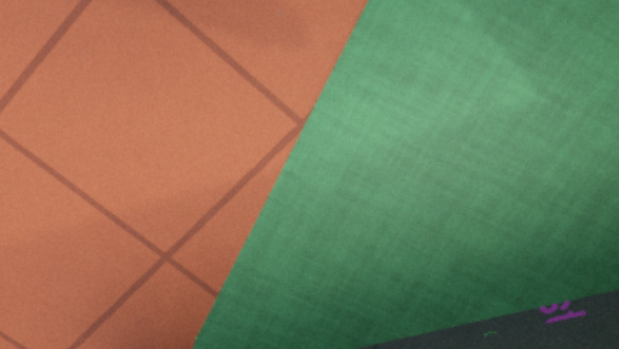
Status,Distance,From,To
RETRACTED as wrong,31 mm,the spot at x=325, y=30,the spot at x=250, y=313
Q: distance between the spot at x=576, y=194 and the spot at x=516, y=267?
~23 mm
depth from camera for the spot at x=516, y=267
~166 mm
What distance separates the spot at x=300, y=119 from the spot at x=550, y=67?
~54 mm
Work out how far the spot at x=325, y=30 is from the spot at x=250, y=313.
~74 mm
